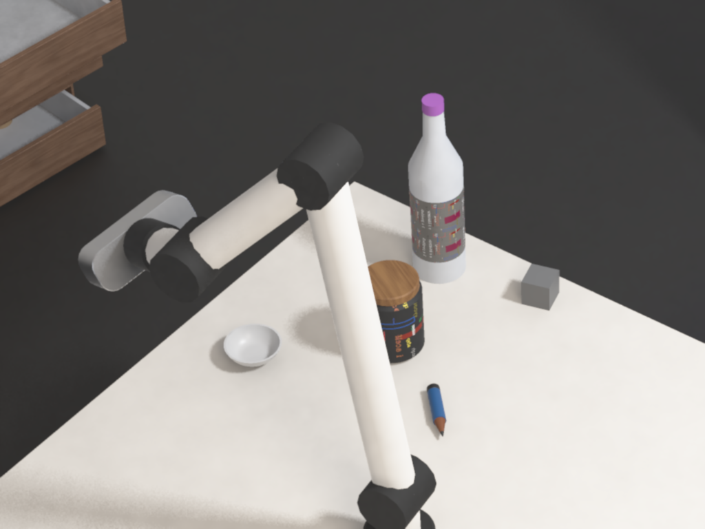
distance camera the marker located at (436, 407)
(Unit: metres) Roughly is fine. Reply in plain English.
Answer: Roughly 3.7 m.
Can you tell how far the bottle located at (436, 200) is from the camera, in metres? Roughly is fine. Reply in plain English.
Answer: About 3.8 m from the camera.
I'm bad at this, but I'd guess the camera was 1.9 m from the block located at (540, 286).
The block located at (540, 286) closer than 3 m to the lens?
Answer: Nope
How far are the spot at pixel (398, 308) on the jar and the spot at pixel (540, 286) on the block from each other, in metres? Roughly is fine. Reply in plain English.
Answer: They're about 0.2 m apart.
